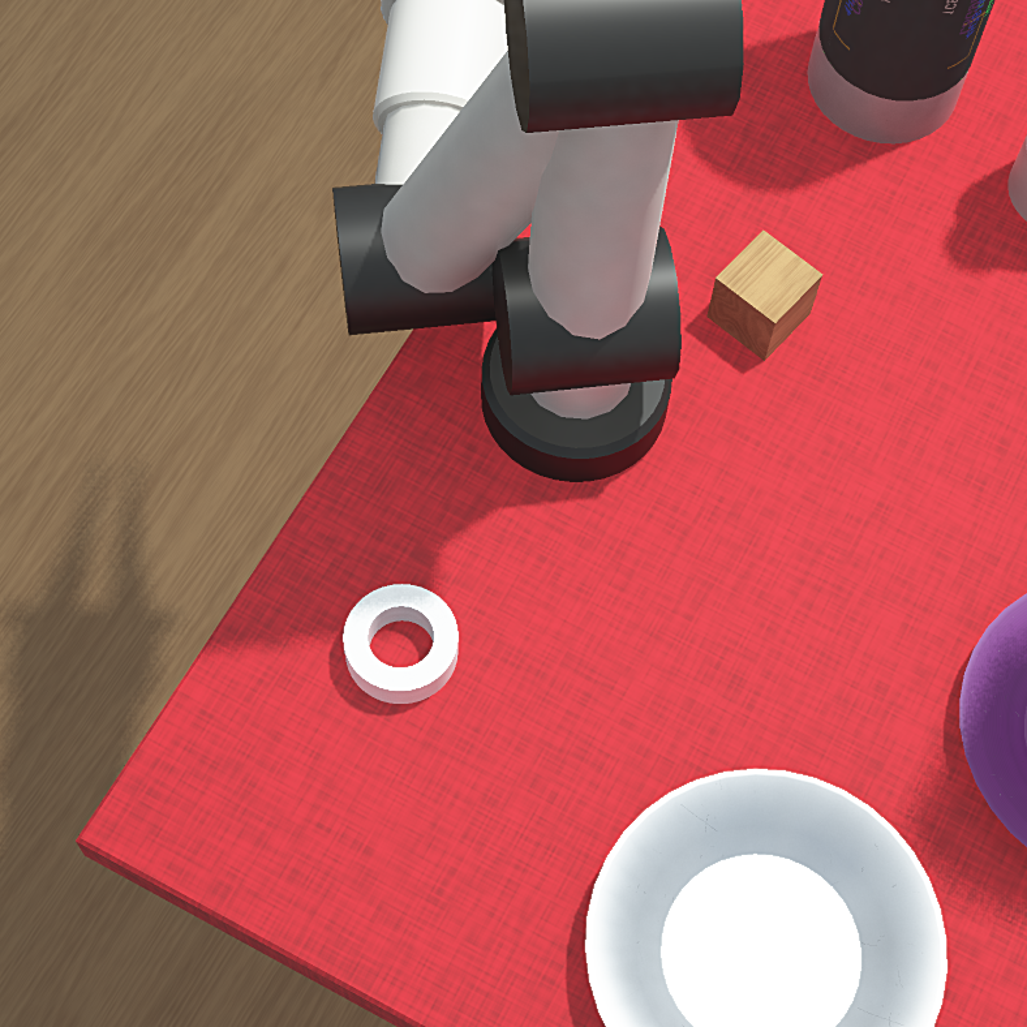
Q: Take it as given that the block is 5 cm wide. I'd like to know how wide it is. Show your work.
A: Actual span = 5.0 cm, as given
No estimate is needed, so the answer is 5.0 cm.
